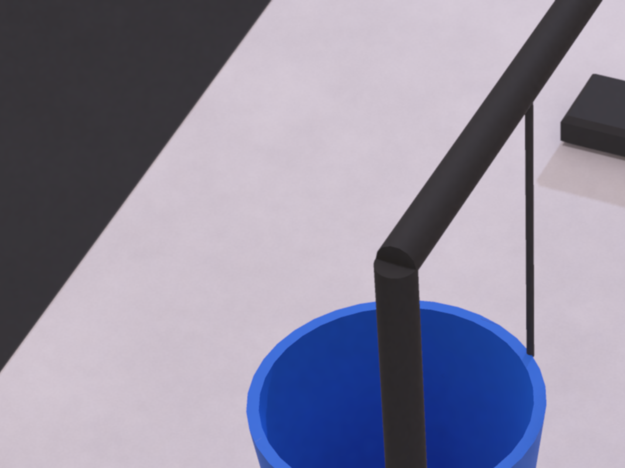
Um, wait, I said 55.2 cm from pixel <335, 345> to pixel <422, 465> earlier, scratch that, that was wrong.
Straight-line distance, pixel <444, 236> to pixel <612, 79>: 9.1 cm.
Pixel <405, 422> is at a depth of 51.7 cm.
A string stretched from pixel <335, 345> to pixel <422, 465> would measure 9 cm.
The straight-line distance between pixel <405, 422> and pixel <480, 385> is 9.9 cm.
